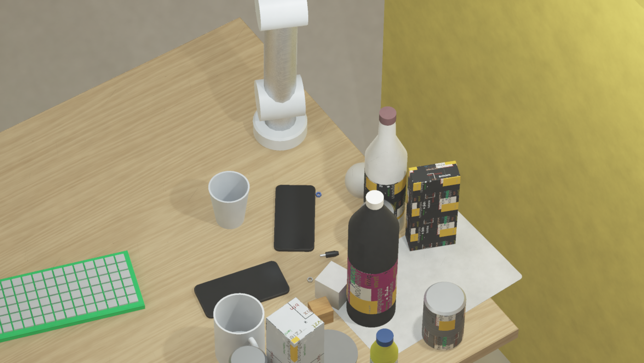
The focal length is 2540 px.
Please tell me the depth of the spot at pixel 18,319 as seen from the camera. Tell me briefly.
About 450 centimeters.

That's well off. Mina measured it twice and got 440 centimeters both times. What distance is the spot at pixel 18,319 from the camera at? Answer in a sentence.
I'll go with the given 440 centimeters.

